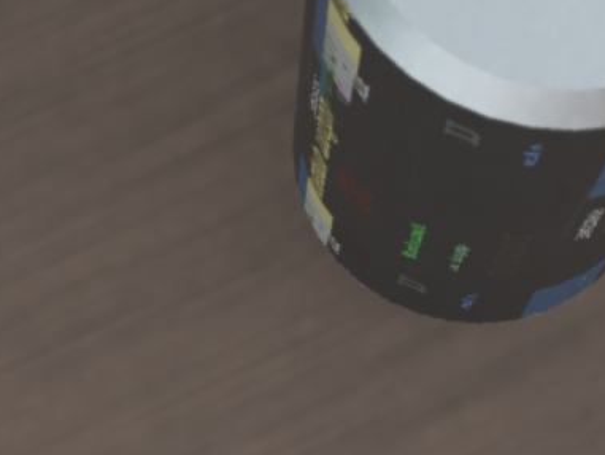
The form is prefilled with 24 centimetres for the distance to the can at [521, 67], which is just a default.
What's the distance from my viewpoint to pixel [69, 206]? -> Approximately 41 centimetres.
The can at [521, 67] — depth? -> Approximately 29 centimetres.
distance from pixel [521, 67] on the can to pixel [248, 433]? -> Approximately 12.9 centimetres.
